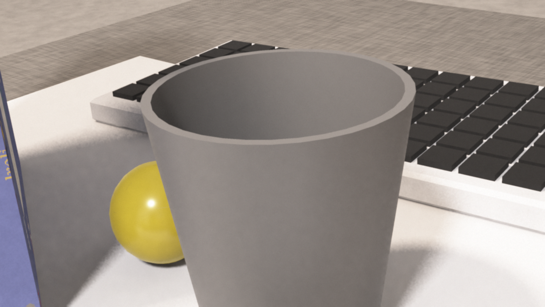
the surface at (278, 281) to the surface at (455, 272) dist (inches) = 3.9
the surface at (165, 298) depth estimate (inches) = 11.2
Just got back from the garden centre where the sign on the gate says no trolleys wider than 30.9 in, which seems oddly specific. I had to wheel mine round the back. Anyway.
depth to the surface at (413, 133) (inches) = 14.4
